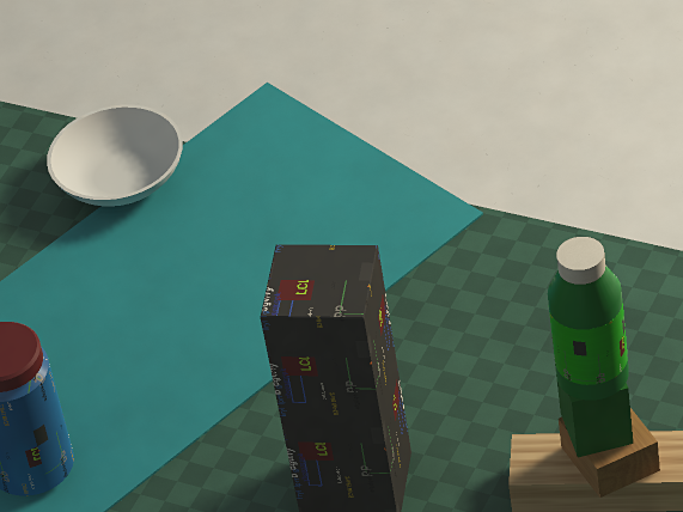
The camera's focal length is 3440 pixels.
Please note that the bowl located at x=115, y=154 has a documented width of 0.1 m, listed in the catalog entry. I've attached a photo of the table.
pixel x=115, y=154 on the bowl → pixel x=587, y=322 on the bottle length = 0.6 m
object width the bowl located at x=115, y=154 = 0.1 m
